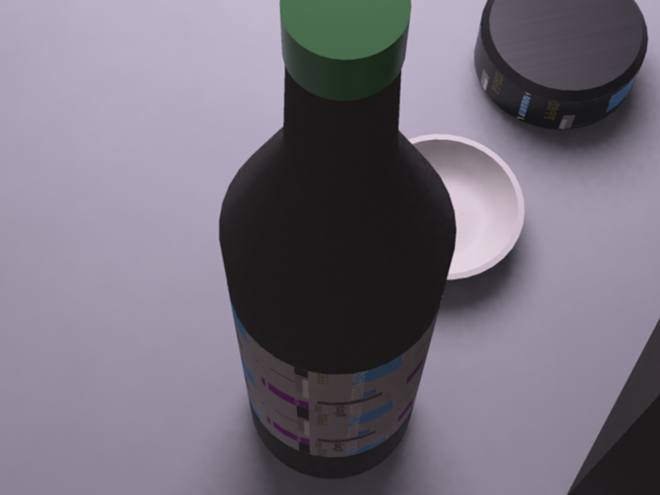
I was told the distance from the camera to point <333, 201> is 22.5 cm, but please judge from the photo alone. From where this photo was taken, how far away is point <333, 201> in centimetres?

31

